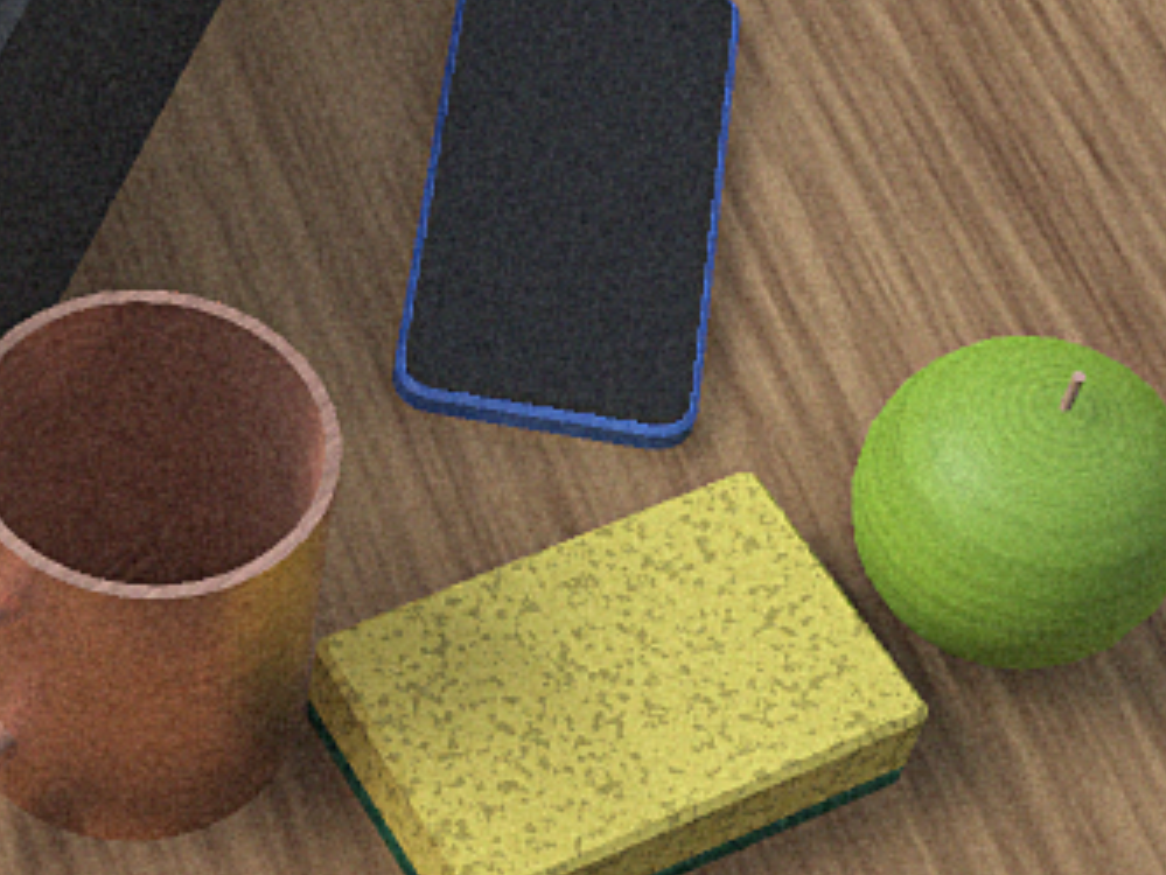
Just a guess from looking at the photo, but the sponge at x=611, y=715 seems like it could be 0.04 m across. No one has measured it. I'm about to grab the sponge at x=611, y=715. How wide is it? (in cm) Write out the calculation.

Distance ≈ 71.1 cm
Opposite edges: (546, 549), (686, 874)
Size in the image = √((686 - 546)² + (874 - 549)²) = 354 px
Focal length ≈ 3350 px
Real size = distance · size in the image / focal length = 71.1 · 354 / 3350 = 7.5 cm
